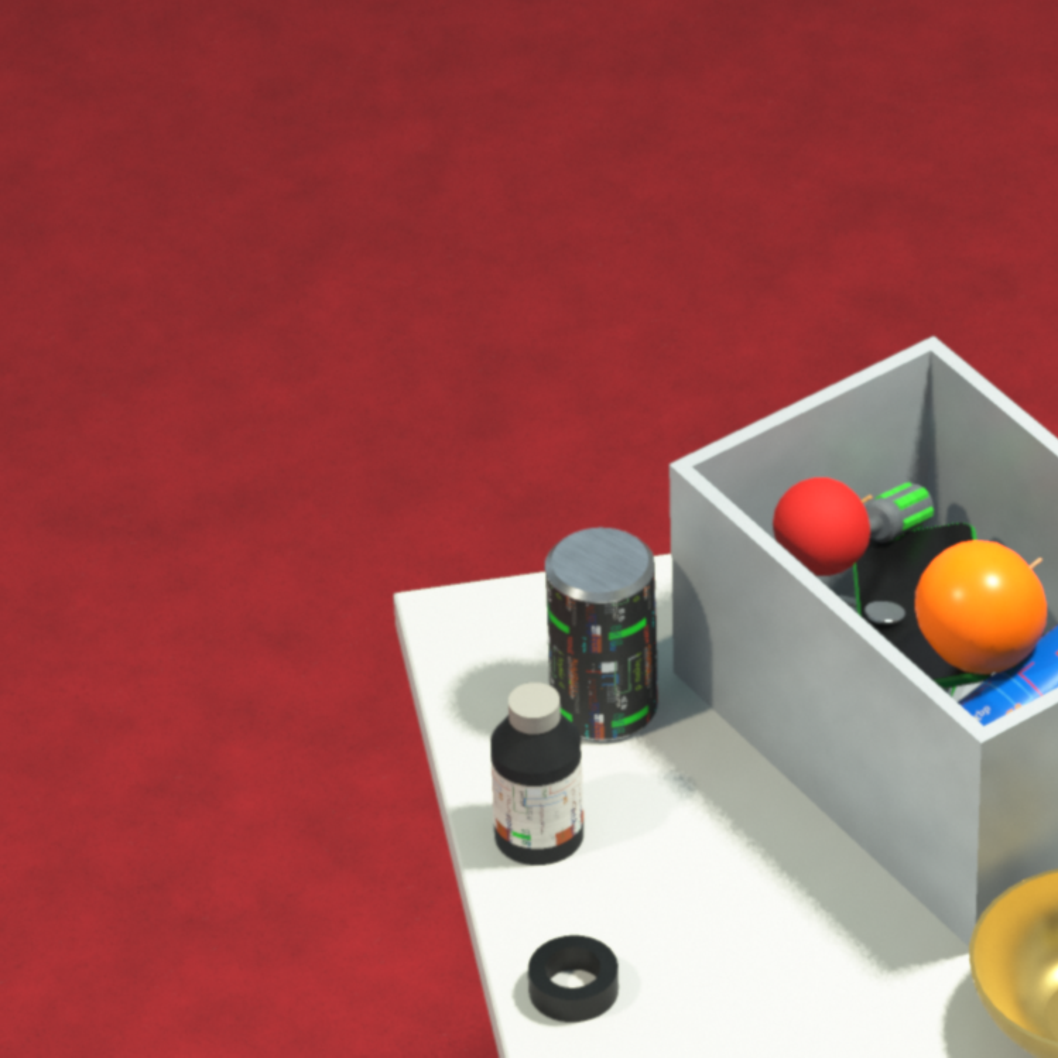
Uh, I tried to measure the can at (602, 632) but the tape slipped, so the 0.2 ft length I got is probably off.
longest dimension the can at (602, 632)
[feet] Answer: 0.4
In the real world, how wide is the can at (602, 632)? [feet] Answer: 0.2
